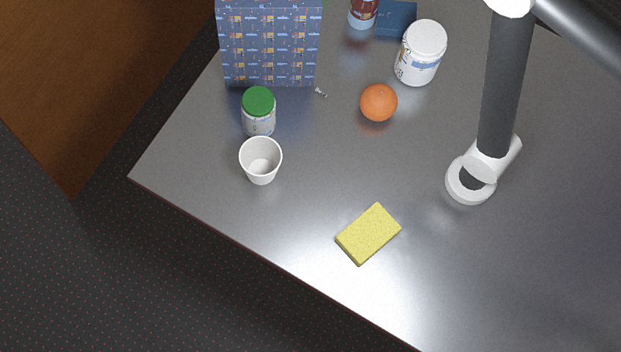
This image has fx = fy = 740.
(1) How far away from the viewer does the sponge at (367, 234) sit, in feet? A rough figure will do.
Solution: 5 feet
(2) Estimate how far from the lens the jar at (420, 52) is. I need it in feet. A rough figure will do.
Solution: 5 feet
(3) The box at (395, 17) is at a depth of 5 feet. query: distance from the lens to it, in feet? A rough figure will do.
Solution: 5 feet
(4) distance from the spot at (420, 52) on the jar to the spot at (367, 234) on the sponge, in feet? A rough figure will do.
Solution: 1 foot
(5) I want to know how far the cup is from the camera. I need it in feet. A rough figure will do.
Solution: 5 feet
